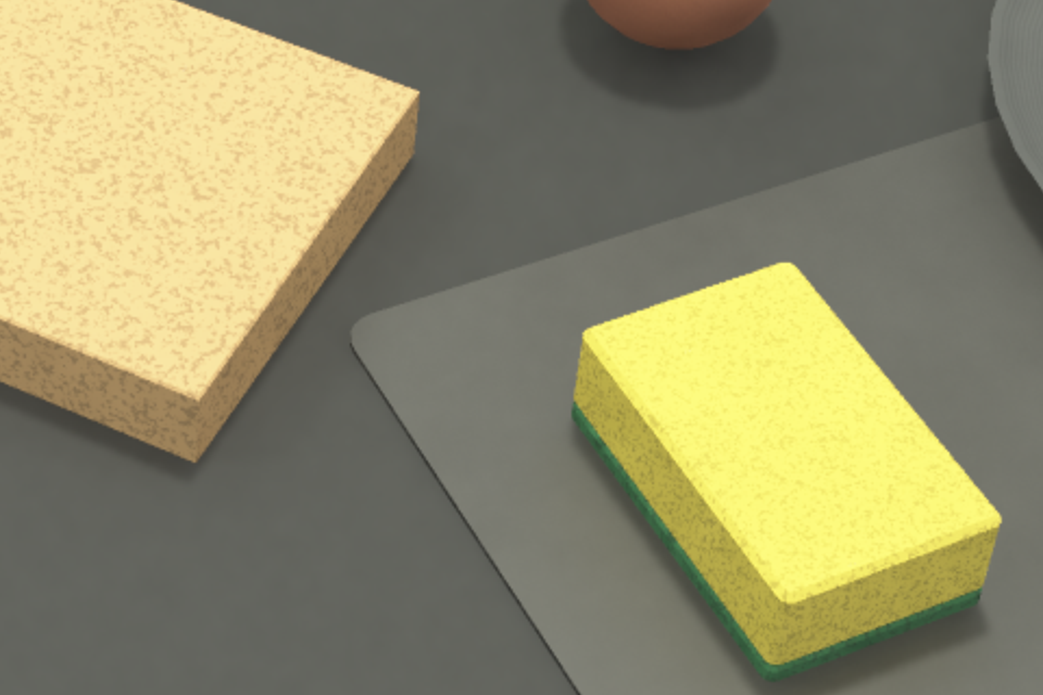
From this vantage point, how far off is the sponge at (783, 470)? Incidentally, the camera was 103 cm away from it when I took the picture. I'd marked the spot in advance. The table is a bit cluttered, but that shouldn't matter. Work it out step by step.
Depth ≈ 103.0 cm (as stated)
So the depth is 103.0 cm.
